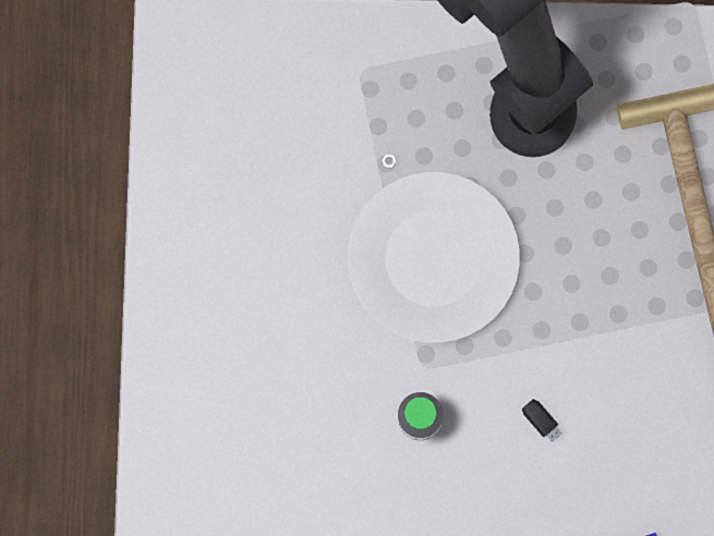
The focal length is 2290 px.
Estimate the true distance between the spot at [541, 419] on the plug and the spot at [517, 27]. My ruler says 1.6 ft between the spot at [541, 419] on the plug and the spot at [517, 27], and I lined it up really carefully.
1.6 ft
